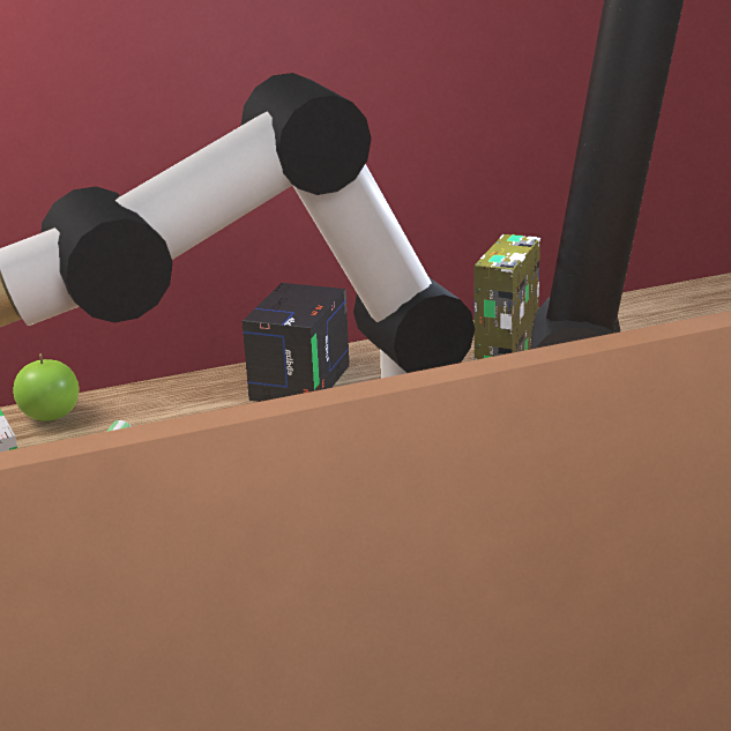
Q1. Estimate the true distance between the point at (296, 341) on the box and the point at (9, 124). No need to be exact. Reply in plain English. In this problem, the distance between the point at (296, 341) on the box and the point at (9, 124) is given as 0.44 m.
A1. Straight-line distance, the point at (296, 341) on the box to the point at (9, 124): 0.44 m.

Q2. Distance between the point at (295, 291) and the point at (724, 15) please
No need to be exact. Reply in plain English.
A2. The vector from the point at (295, 291) to the point at (724, 15) has a length of 0.71 m.

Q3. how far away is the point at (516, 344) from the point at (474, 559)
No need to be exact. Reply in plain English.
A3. The direct distance between the point at (474, 559) and the point at (516, 344) works out to 0.39 m.

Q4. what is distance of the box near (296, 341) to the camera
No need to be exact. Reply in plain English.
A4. The distance from the camera to the box near (296, 341) is 1.11 m.

